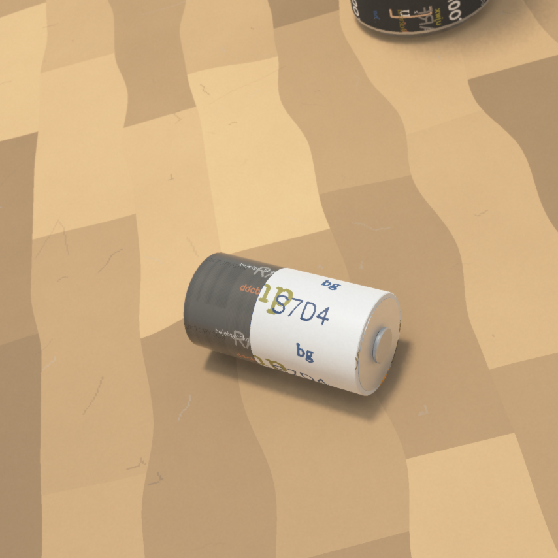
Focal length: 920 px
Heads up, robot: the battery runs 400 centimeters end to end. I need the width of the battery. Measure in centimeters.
2.5 centimeters

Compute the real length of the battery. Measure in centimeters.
I think there's been a mix-up: it looks like 5.5 centimeters, not 400 centimeters.

